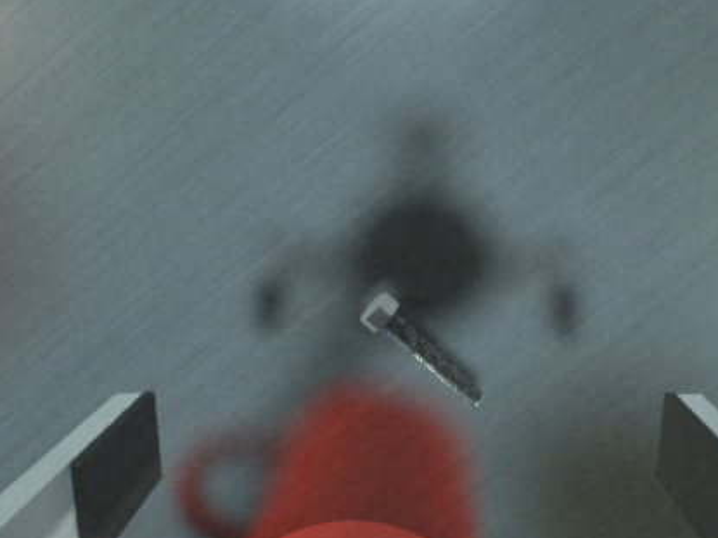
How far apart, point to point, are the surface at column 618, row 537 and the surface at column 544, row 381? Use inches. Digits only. 2
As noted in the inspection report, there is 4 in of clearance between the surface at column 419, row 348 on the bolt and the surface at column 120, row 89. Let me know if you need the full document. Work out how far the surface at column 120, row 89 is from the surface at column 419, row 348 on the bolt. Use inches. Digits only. 4
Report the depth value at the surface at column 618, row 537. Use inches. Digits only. 6
